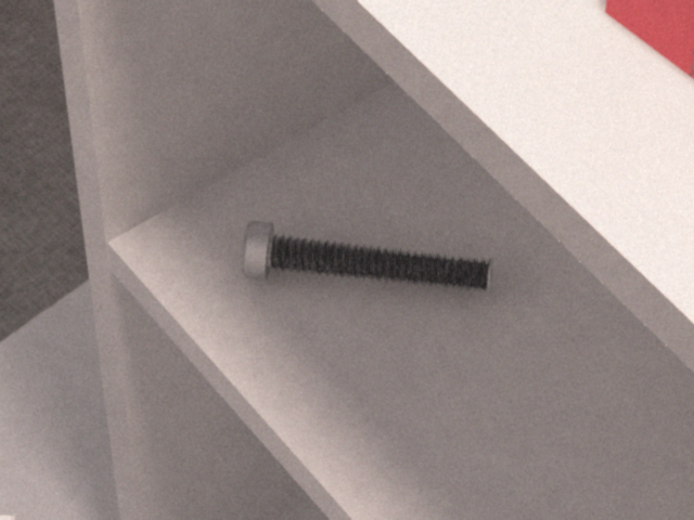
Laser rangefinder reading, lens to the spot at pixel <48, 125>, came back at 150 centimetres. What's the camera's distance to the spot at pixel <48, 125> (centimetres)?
150 centimetres
